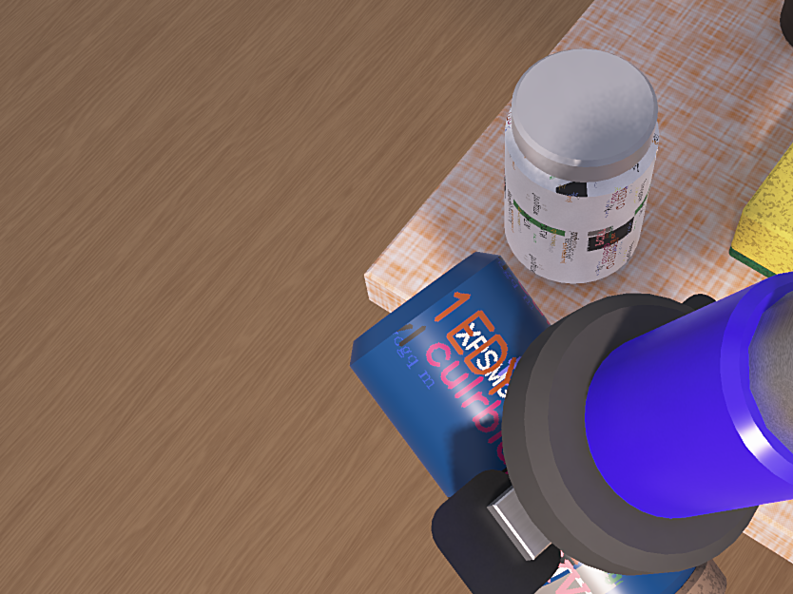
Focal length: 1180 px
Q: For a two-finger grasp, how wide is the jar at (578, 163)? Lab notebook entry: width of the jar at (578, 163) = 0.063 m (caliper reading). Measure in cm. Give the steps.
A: Real size ≈ 6.3 cm (from the question)
No estimate is needed, so the answer is 6.3 cm.
